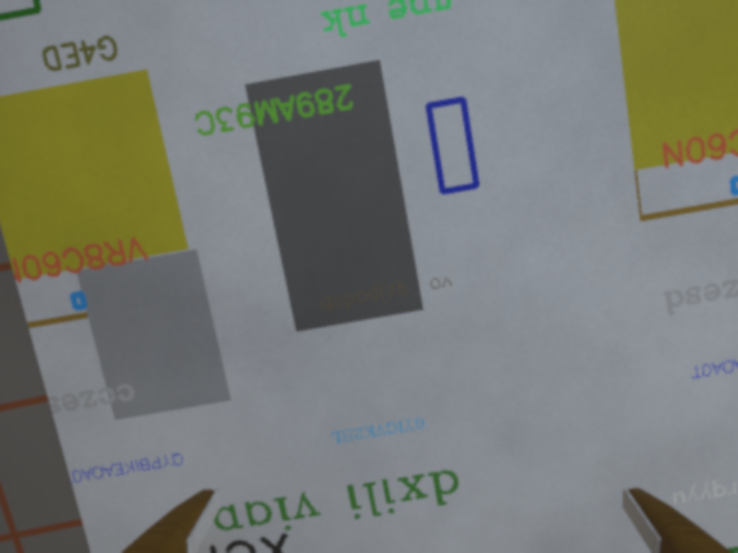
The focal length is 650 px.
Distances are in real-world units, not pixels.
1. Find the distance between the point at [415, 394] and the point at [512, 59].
93 mm
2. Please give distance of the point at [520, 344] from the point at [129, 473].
116 mm
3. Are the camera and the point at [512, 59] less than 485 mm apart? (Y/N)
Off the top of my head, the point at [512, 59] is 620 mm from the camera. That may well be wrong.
Y
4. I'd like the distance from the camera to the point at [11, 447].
187 mm
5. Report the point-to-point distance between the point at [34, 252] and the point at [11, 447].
57 mm
